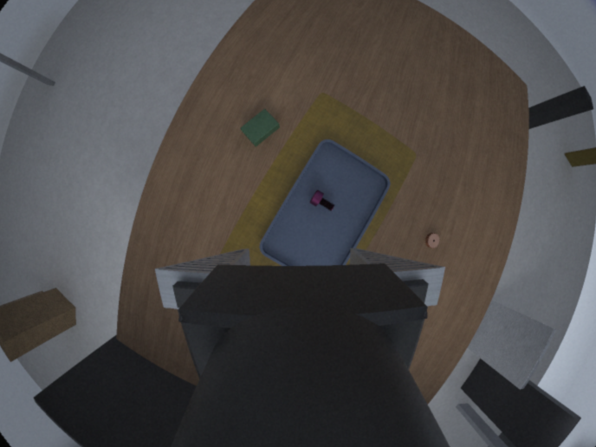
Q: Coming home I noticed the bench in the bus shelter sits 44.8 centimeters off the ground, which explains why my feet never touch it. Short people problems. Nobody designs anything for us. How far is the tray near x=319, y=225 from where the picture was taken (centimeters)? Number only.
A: 46
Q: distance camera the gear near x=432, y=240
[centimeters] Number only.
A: 45.8
